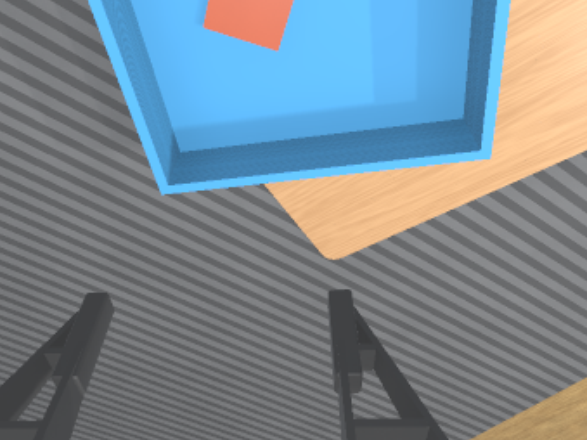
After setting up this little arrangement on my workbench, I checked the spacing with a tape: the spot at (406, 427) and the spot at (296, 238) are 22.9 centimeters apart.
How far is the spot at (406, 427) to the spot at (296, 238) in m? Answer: 0.229 meters
